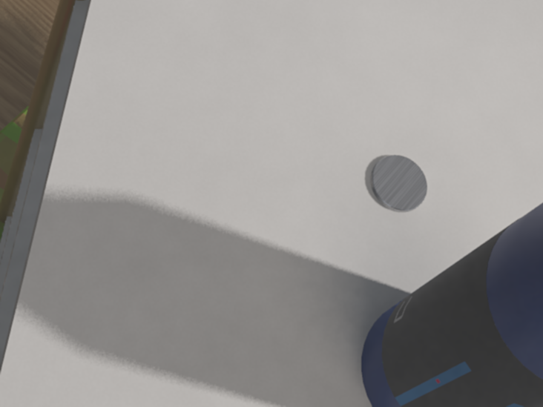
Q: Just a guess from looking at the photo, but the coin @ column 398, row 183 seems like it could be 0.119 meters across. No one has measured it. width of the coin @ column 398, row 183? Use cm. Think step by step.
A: Depth ≈ 33.8 cm
Endpoints: (377, 162), (419, 204)
Apparent size = √((419 - 377)² + (204 - 162)²) = 59 px
Focal length ≈ 1110 px
True size = depth · apparent size / focal length = 33.8 · 59 / 1110 = 1.8 cm
